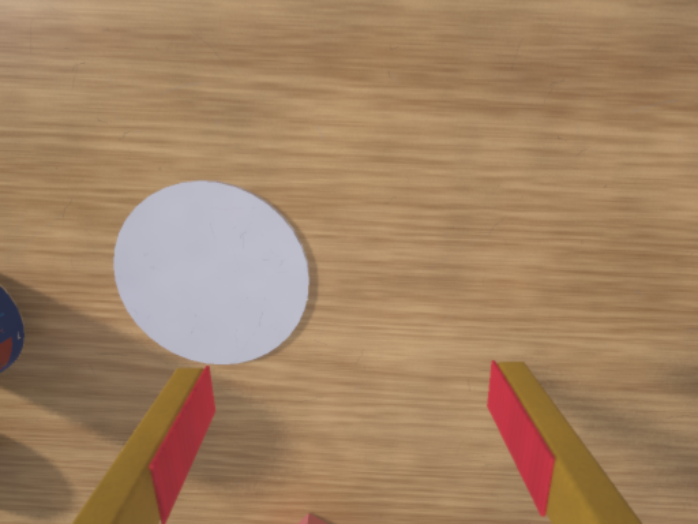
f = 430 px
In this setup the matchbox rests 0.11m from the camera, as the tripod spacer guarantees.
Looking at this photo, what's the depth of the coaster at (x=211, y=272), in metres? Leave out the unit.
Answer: 0.21
